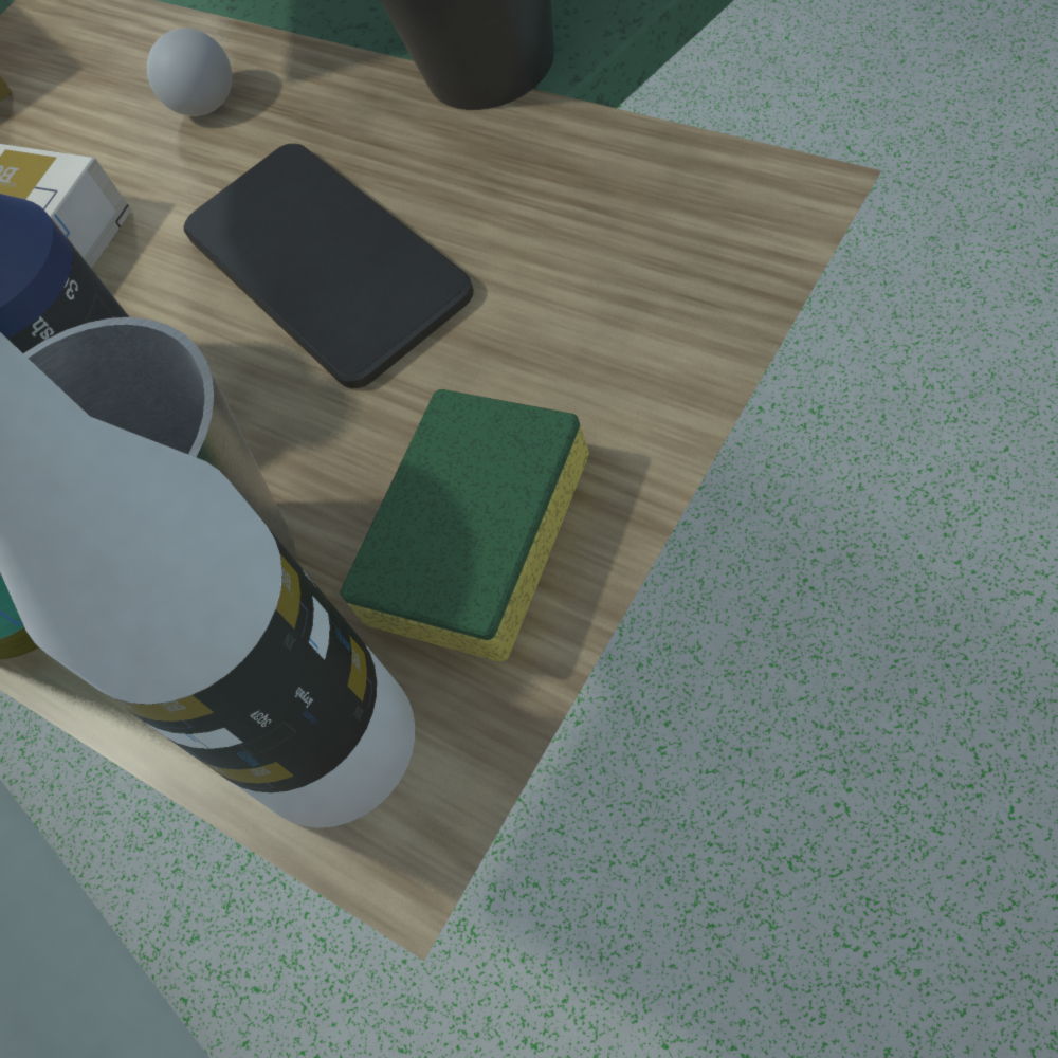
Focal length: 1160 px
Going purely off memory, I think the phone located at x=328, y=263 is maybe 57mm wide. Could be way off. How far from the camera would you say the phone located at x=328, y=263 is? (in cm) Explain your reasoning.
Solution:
Actual size ≈ 7.2 cm
Opposite edges: (272, 319), (379, 205)
Size in pixels = √((379 − 272)² + (319 − 205)²) = 156 px
Distance from the camera = focal length × actual size / size in pixels = 1160 × 7.2 / 156 = 53.5 cm
